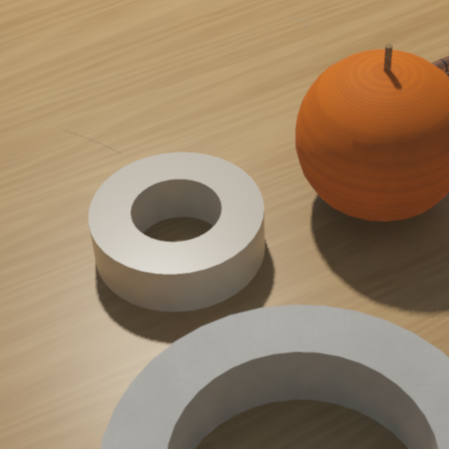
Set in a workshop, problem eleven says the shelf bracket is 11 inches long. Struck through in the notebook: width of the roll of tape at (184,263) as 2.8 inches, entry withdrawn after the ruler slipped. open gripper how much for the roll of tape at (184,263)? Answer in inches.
2.3 inches
